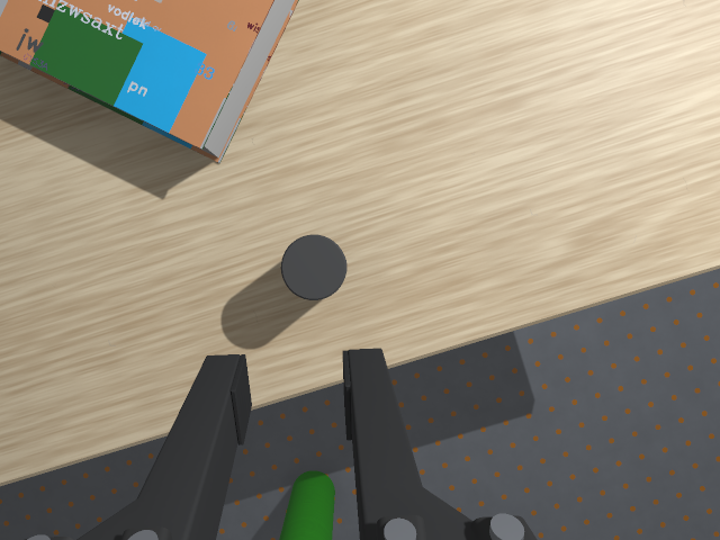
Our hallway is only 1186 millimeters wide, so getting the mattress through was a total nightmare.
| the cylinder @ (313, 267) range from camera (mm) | 195 |
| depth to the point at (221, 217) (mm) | 232 |
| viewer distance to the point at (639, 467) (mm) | 1007 |
